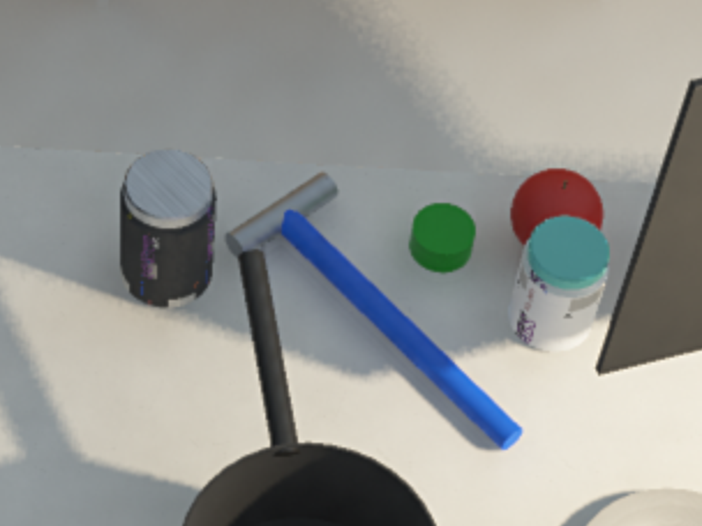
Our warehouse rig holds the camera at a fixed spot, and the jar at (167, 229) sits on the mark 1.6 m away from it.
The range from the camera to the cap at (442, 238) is 1.71 m.
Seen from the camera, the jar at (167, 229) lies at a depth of 1.6 m.
